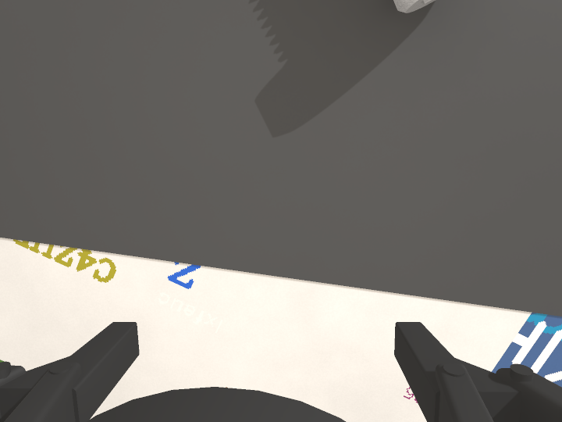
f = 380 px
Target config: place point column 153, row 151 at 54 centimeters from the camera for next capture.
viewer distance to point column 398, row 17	14 centimeters.
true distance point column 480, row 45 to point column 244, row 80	9 centimeters.
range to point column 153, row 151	15 centimeters.
